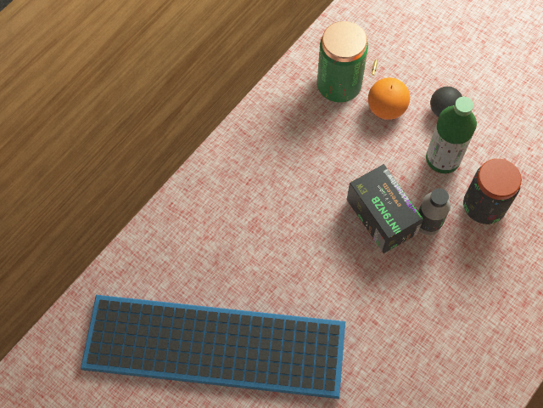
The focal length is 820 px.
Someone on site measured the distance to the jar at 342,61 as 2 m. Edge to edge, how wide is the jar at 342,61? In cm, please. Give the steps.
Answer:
Distance from the camera ≈ 200.0 cm (from the question)
Opposite edges: (319, 59), (365, 63)
Size in pixels = sqrt((365 - 319)^2 + (63 - 59)^2) = 46 px
Actual size = distance from the camera * size in pixels / focal length = 200.0 * 46 / 820 = 11.2 cm
